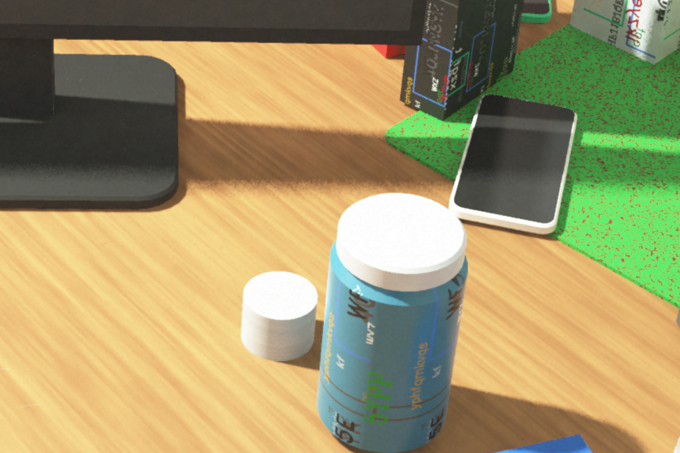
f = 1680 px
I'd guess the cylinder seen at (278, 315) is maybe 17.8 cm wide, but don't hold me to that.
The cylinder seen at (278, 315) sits 92.8 cm from the camera.
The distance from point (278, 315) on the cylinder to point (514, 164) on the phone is 24.1 cm.
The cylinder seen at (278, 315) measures 4 cm across.
